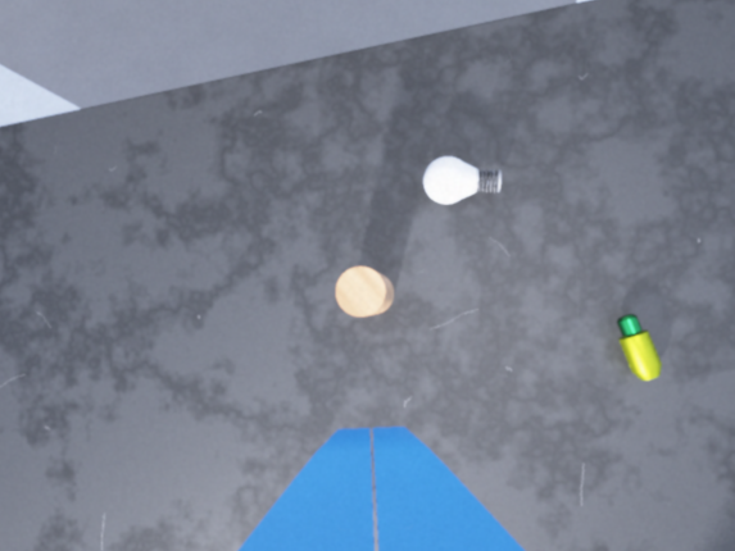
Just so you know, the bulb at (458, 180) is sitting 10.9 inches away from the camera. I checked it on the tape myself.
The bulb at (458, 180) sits 10.9 inches from the camera.
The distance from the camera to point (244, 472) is 12.1 inches.
